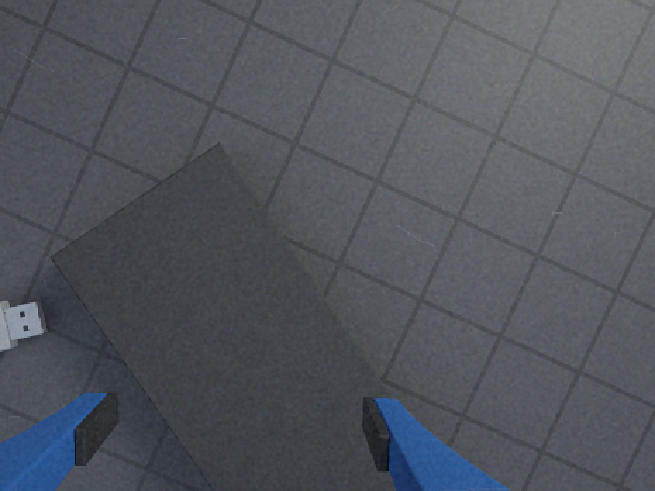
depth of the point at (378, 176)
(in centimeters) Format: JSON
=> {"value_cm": 21.9}
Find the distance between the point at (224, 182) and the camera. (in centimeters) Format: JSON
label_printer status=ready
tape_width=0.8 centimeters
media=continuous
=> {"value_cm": 19.3}
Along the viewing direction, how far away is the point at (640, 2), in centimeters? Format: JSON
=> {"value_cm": 22.8}
